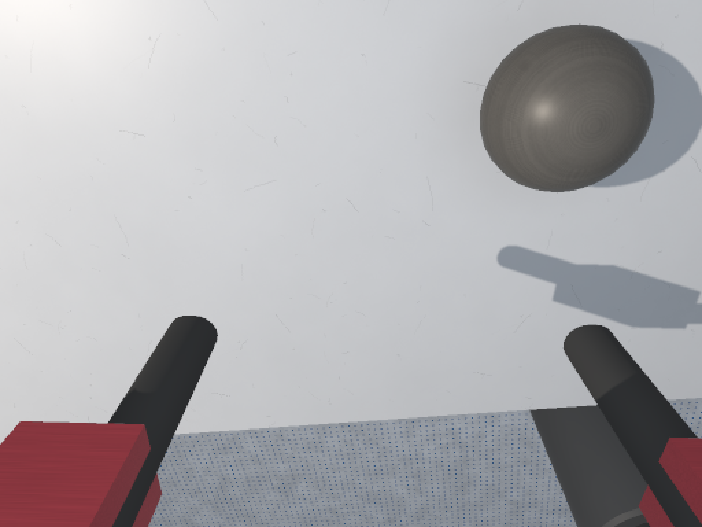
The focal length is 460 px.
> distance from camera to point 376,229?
260 mm
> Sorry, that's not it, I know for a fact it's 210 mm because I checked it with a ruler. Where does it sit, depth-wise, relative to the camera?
210 mm
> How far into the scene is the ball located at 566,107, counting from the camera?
134 mm
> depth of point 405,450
1270 mm
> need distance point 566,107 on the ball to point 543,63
15 mm
